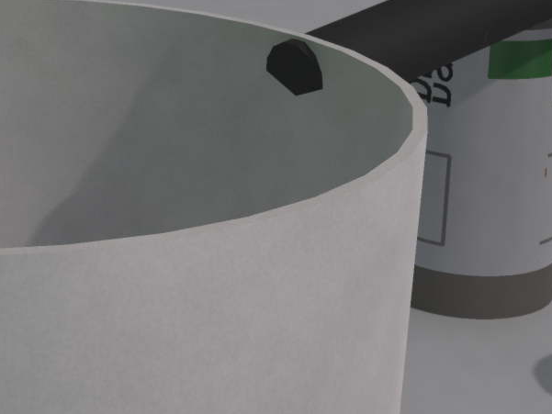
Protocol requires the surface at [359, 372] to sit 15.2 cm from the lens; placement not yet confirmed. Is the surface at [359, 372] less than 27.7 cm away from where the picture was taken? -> Nope.
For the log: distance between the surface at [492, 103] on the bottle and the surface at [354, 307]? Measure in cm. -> 22.5 cm.
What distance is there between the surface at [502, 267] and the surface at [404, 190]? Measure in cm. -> 22.6 cm.
